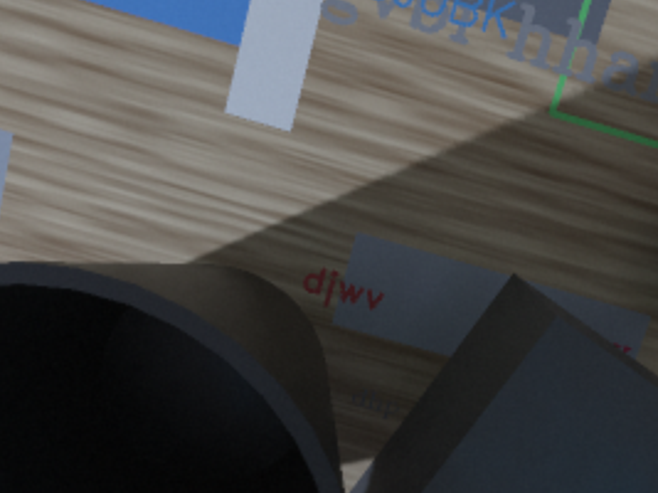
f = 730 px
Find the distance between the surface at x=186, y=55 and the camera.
7.6 inches
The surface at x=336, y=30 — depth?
7.4 inches
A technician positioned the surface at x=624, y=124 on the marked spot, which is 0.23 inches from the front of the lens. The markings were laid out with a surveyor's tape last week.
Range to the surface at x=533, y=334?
5.6 inches
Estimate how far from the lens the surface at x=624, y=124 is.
About 7.2 inches, going by the photo. Is 0.23 inches a typo?
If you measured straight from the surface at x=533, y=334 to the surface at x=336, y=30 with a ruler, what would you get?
3.7 inches
